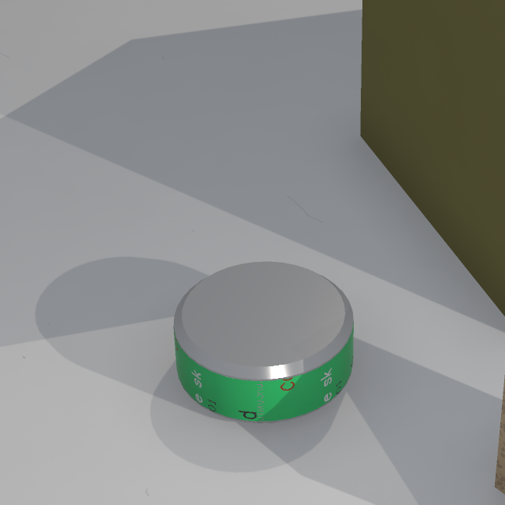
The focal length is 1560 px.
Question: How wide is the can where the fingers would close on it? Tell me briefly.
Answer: The can measures 3 inches across.

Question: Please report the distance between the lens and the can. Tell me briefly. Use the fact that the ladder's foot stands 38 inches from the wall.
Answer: The camera sees the can at a depth of 28 inches.

